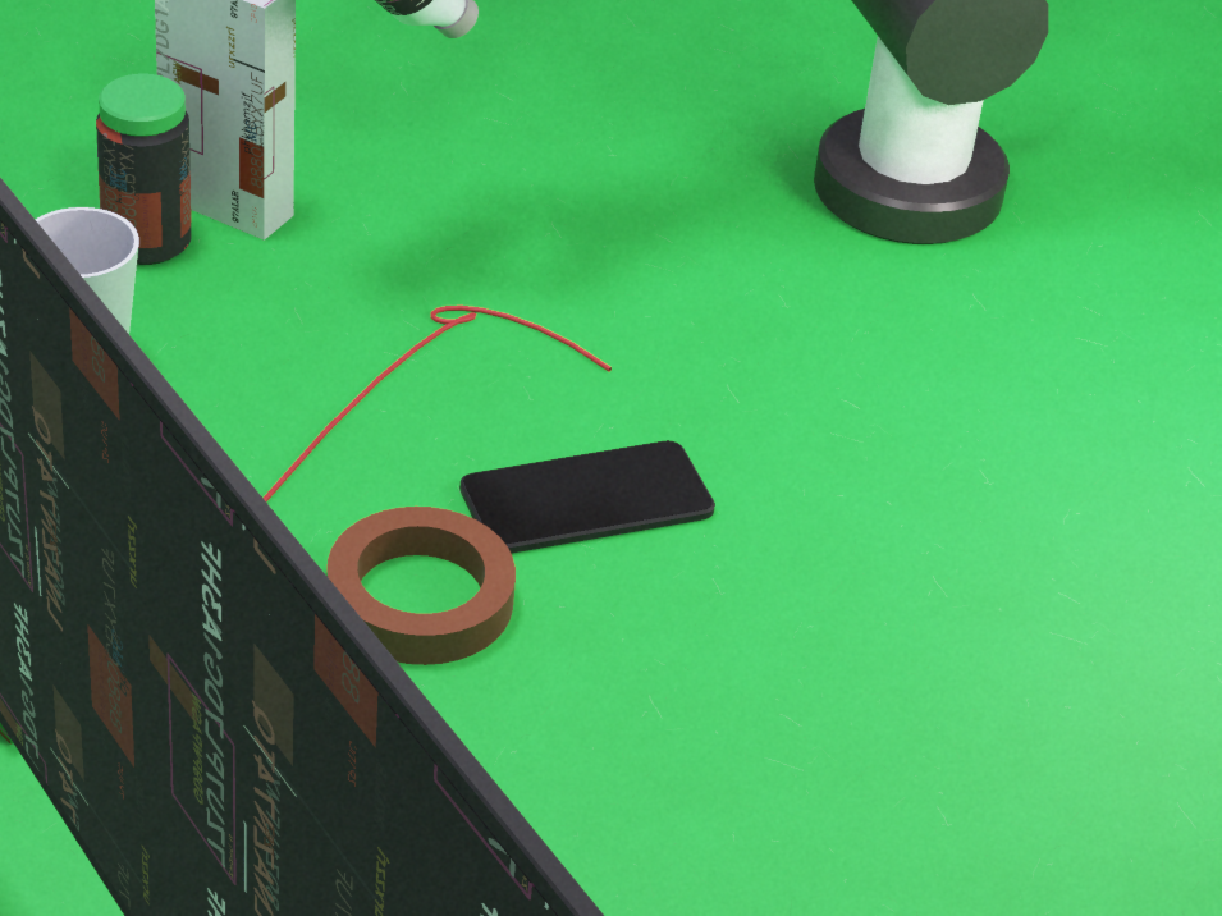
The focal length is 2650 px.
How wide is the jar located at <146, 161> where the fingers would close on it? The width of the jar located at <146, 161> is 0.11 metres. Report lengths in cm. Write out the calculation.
True size ~ 11.0 cm, as given
There's nothing to calculate: the width is 11.0 cm.
